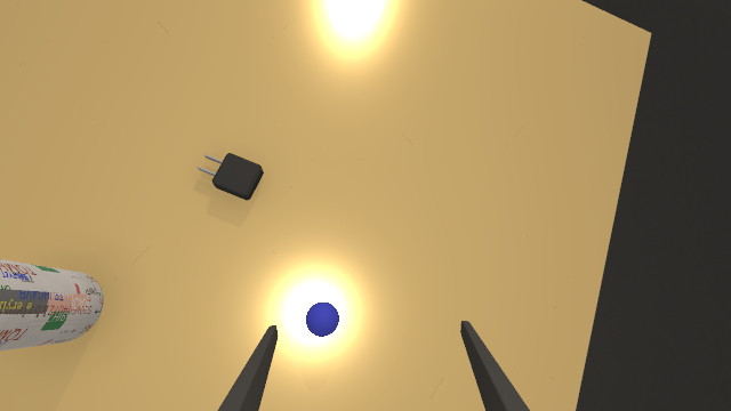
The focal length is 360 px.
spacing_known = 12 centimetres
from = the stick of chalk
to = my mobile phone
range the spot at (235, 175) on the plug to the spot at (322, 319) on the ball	14.3 centimetres
